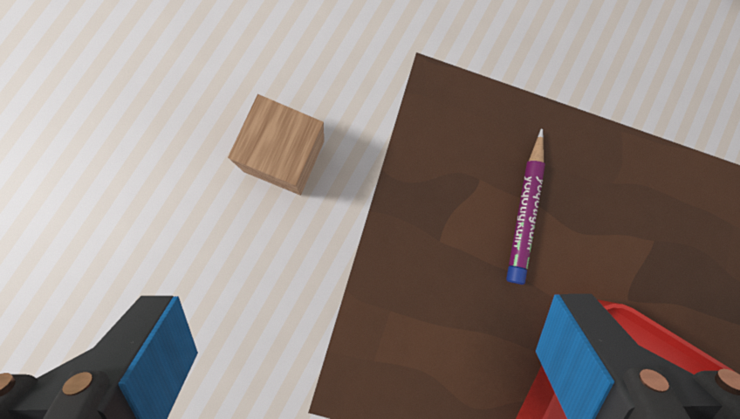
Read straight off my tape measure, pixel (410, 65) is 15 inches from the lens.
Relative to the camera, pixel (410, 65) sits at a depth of 15 inches.
